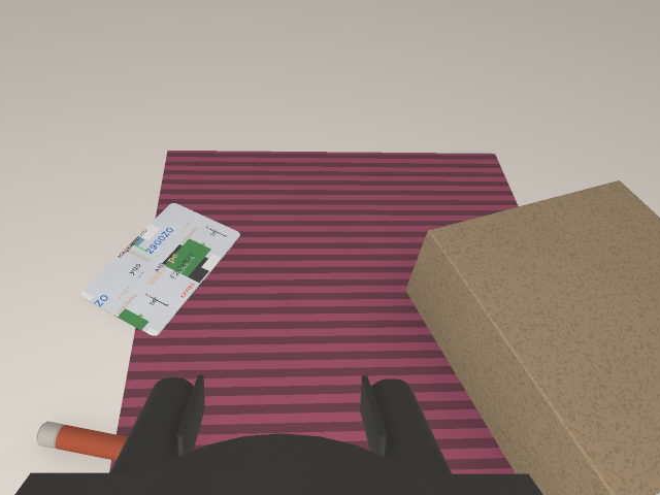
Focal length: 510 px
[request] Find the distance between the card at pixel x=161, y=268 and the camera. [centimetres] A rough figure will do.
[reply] 30 cm.
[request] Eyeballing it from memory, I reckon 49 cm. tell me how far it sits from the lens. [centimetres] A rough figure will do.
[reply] 30 cm.
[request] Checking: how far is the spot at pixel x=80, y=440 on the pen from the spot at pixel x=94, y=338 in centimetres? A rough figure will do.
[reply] 6 cm.
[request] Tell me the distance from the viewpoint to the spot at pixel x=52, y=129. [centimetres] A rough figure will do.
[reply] 37 cm.
